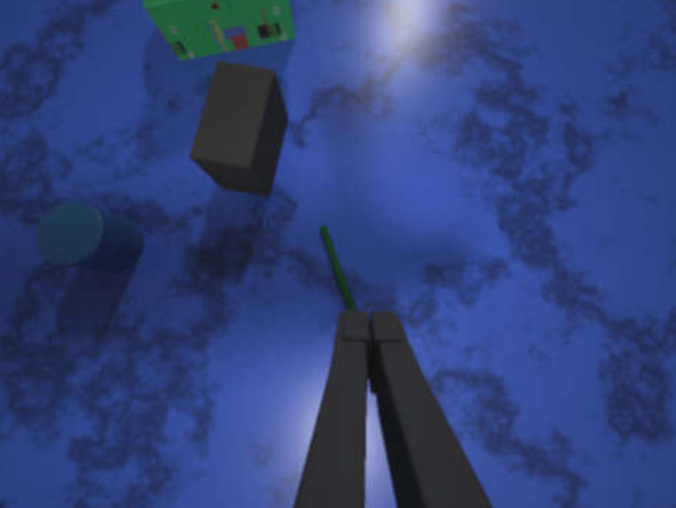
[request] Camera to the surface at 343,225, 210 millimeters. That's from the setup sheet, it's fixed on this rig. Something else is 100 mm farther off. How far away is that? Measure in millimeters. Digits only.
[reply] 310
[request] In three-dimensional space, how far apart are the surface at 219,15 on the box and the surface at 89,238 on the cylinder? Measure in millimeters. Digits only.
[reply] 186
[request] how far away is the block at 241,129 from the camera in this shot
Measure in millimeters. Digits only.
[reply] 172
